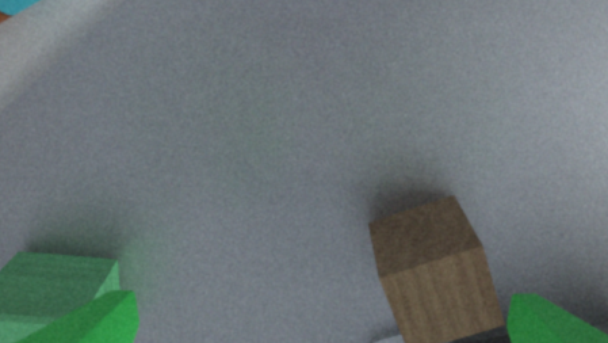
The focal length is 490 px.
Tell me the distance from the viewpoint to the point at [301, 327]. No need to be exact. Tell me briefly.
The scene depth at the point at [301, 327] is 17 centimeters.
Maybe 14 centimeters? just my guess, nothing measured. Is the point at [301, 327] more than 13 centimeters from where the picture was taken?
Yes
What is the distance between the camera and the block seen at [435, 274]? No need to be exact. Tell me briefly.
The block seen at [435, 274] sits 13 centimeters from the camera.
